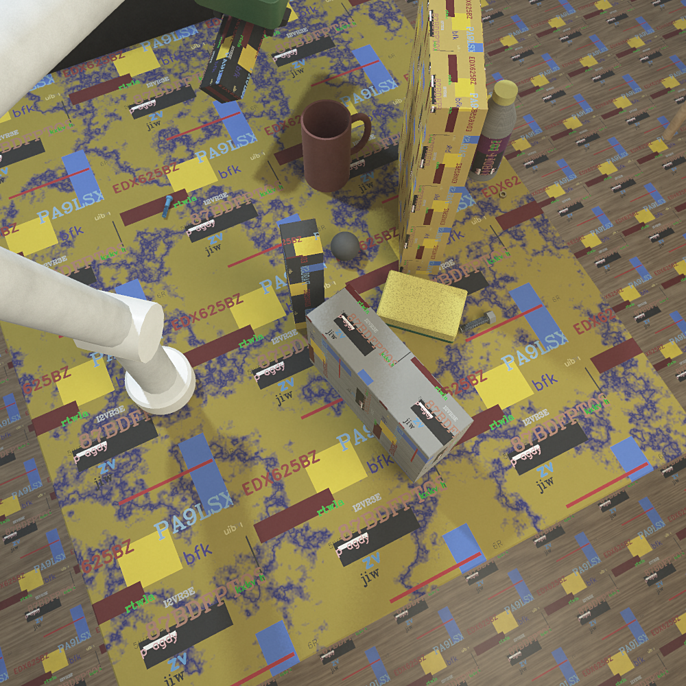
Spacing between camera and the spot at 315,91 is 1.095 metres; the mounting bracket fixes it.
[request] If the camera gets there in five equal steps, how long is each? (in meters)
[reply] Going by the figure you gave, it's 0.219 metres.
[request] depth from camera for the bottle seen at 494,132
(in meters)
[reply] Depth: 0.925 metres.
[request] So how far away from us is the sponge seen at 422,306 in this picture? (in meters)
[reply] That's 0.917 metres.
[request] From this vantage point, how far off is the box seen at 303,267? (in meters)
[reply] It's 0.771 metres away.
